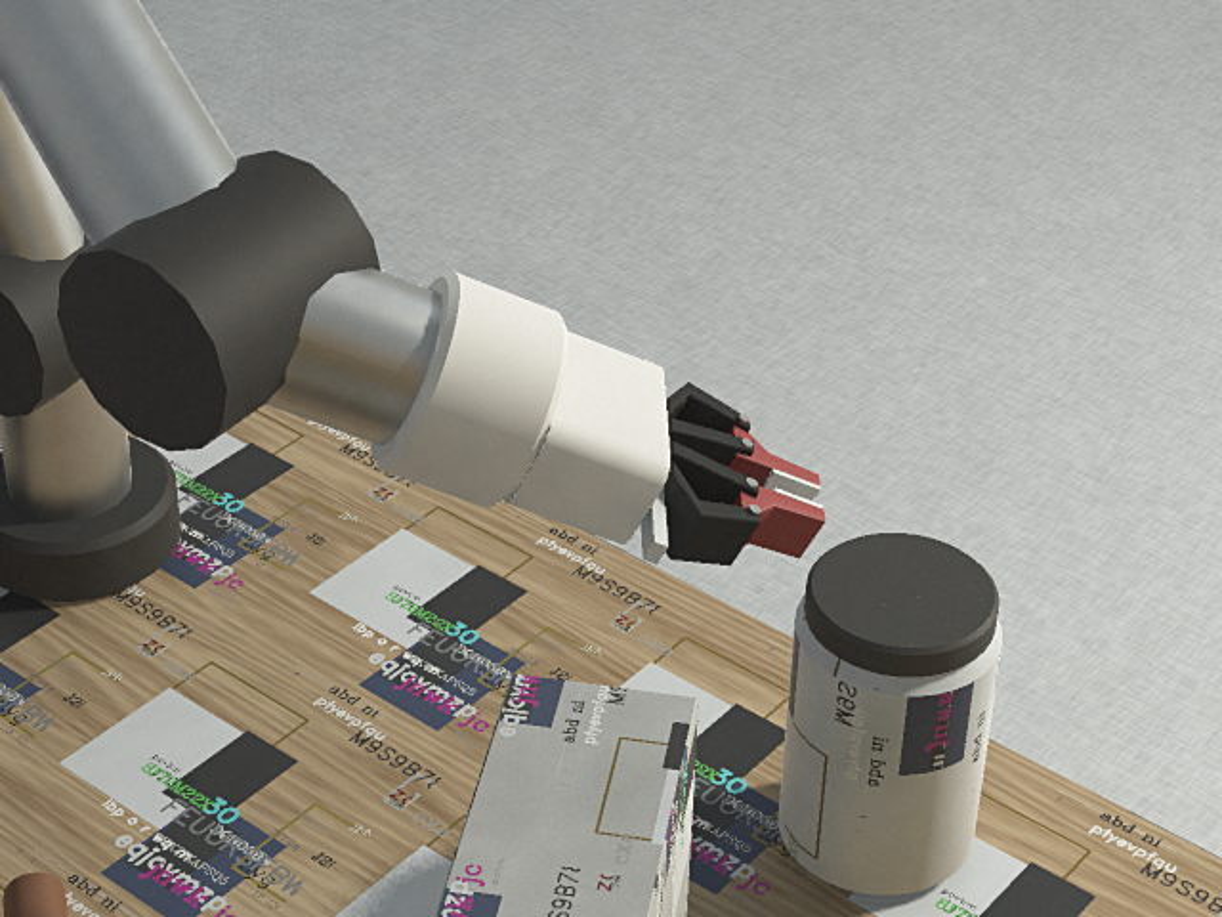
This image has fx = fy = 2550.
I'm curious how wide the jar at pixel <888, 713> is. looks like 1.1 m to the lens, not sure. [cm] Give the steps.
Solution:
Distance from the camera ≈ 102.2 cm
Opposite edges: (789, 699), (987, 728)
Size in pixels = √((987 − 789)² + (728 − 699)²) = 200 px
Actual size = distance from the camera × size in pixels / focal length = 102.2 × 200 / 2550 = 8.0 cm
